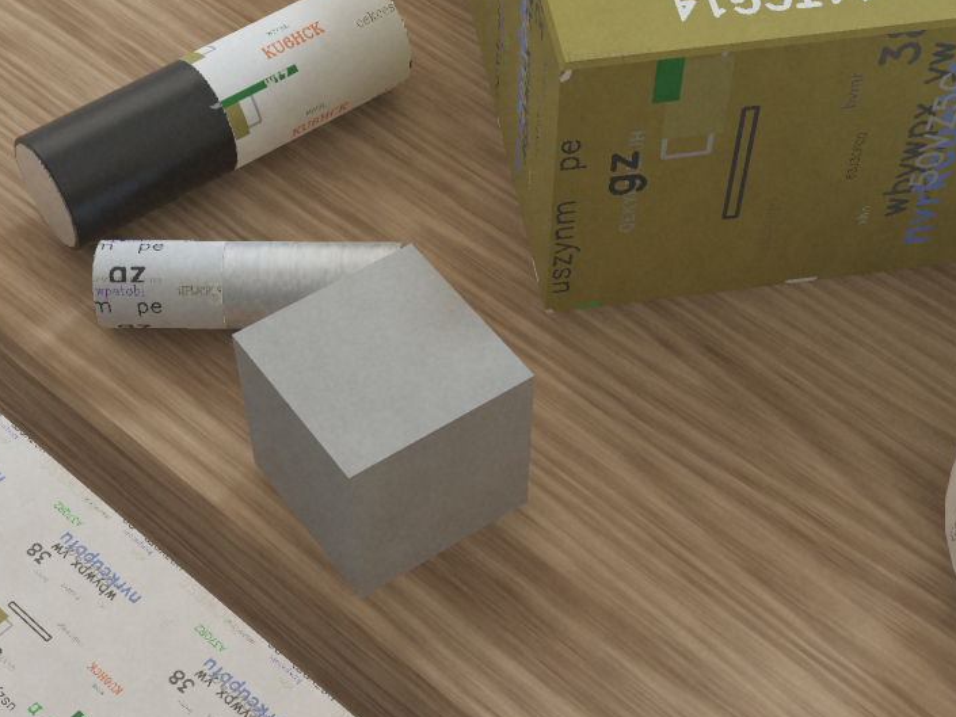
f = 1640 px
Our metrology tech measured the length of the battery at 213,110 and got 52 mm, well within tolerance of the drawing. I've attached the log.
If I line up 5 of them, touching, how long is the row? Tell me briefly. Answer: Going by the figure you gave, it's 260 mm.
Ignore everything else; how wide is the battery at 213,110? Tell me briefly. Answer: 15 mm
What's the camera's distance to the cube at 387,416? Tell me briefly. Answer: The camera is 162 mm from the cube at 387,416.
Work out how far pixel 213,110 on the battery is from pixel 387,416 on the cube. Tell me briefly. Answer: It comes to 60 mm.
